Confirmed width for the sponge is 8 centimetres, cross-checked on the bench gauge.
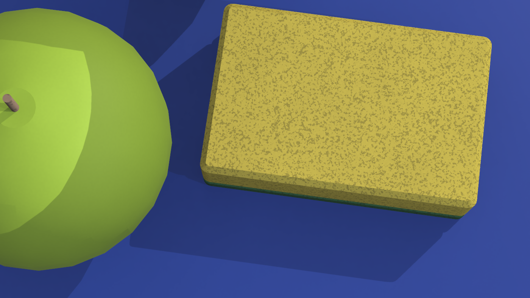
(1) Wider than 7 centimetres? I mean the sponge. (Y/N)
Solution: Y
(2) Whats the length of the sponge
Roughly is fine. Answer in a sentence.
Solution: Along its longest axis, the sponge measures 12 centimetres.
